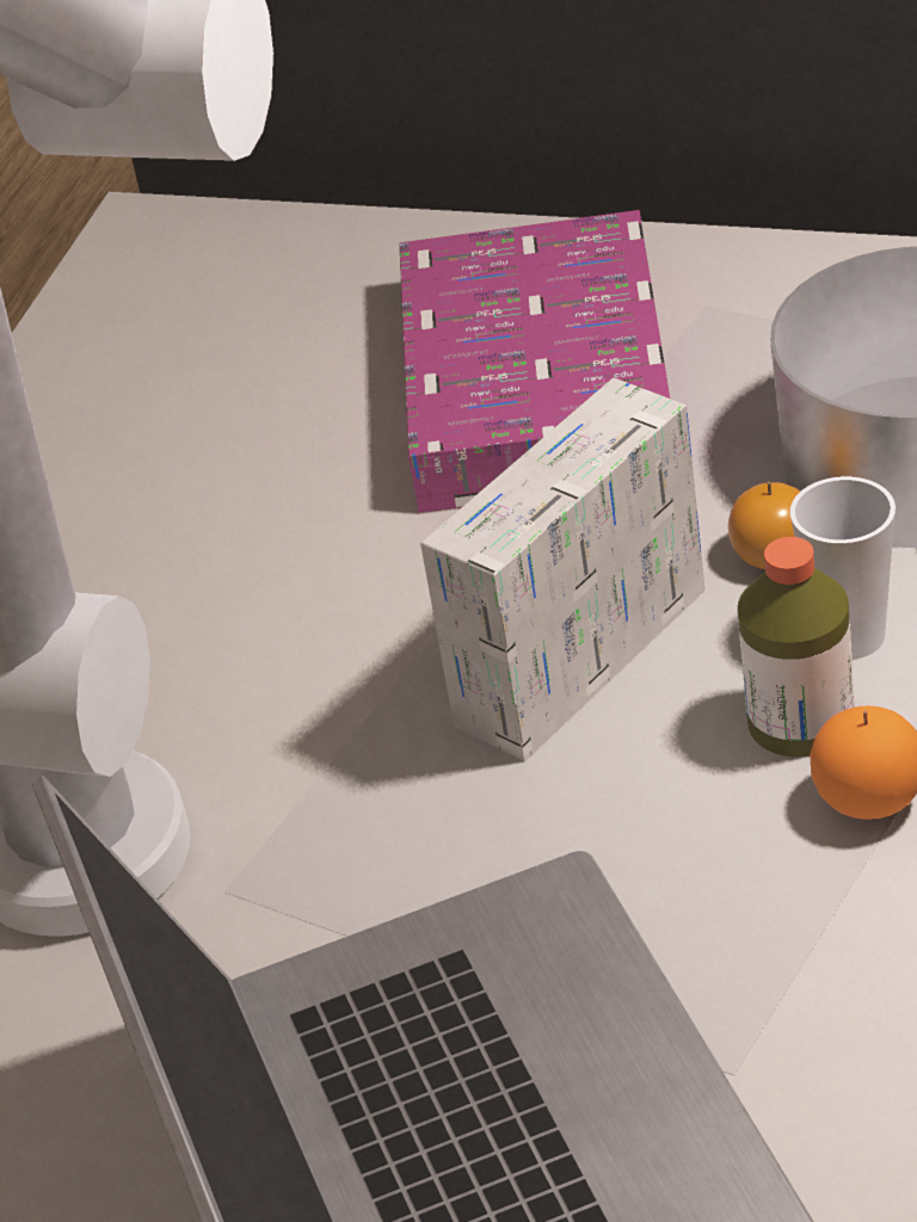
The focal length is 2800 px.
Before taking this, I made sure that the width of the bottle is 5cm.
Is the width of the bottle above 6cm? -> nope
